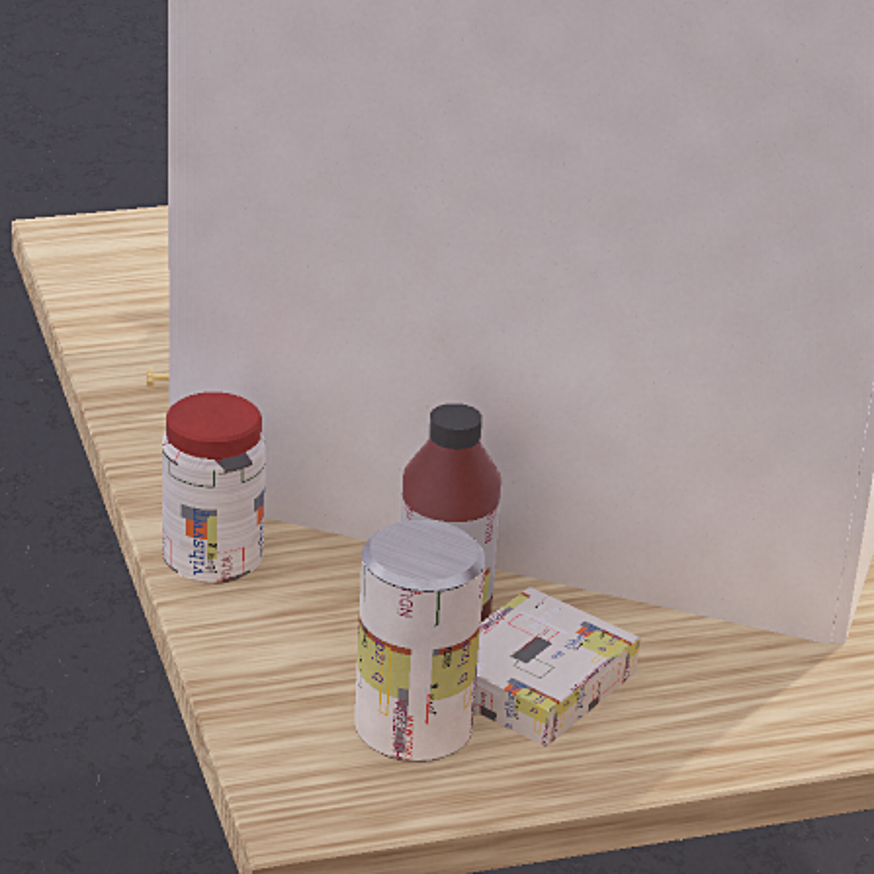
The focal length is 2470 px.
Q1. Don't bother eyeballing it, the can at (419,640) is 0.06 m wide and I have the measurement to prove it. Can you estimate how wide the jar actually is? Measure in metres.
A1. 0.06 m

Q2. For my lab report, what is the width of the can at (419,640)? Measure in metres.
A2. 0.06 m

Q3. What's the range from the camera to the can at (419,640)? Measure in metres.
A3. 1.23 m

